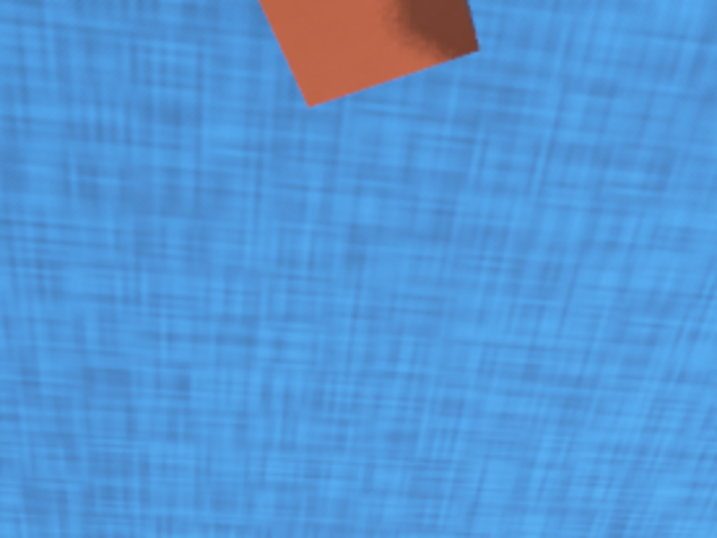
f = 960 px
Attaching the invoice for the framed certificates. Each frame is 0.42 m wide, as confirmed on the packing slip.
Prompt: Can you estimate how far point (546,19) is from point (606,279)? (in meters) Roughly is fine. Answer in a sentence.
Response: Point (606,279) and point (546,19) are 0.07 m apart.

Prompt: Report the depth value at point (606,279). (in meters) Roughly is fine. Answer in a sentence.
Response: The range from the camera to point (606,279) is 0.23 m.

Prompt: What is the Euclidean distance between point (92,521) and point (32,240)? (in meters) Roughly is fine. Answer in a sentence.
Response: The vector from point (92,521) to point (32,240) has a length of 0.1 m.

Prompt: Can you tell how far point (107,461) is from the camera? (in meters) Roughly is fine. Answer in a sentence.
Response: Seen from the camera, point (107,461) lies at a depth of 0.27 m.

